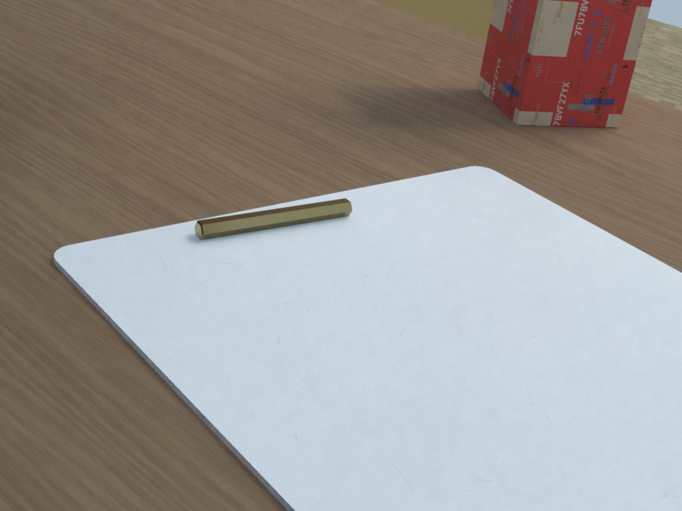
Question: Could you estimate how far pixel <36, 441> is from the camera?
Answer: 32.6 cm.

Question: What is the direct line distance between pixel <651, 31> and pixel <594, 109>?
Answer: 448 cm.

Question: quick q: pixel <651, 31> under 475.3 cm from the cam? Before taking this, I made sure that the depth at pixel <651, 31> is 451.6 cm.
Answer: Yes.

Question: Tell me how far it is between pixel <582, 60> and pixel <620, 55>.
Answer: 2.4 cm.

